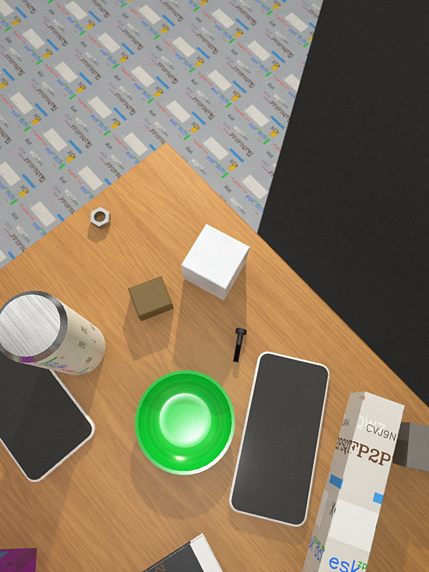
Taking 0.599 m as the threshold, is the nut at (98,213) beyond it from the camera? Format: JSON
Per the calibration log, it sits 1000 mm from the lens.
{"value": true}

